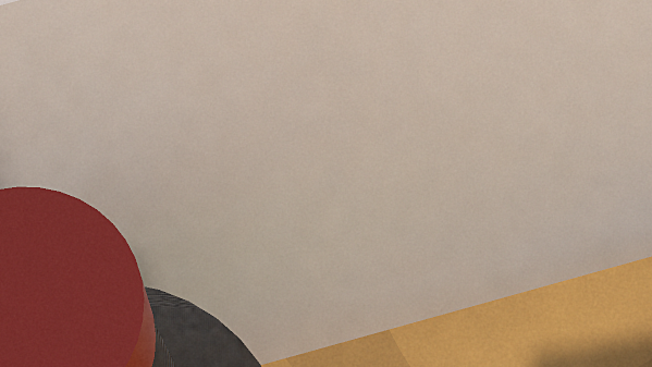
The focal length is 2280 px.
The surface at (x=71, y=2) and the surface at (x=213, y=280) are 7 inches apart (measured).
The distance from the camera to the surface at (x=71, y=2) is 15 inches.
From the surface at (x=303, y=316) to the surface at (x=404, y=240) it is 2 inches.
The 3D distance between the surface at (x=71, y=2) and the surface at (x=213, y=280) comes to 7 inches.
